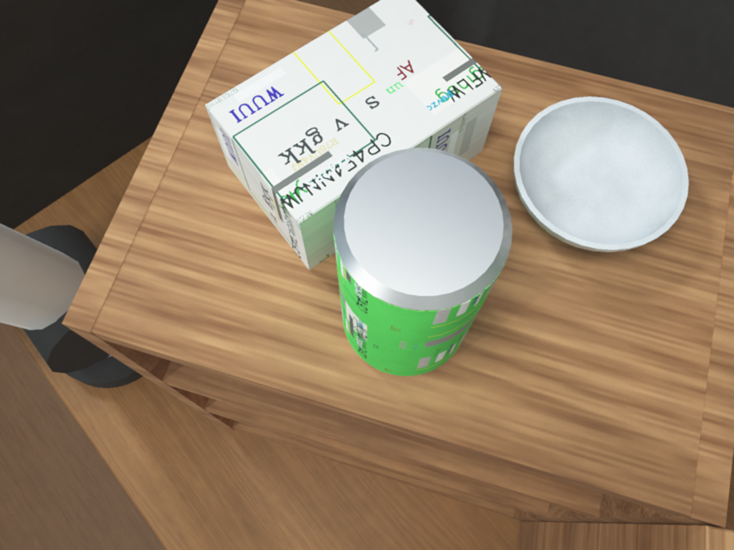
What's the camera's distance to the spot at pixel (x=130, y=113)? 1.054 m
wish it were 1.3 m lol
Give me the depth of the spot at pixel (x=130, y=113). 1.054 m
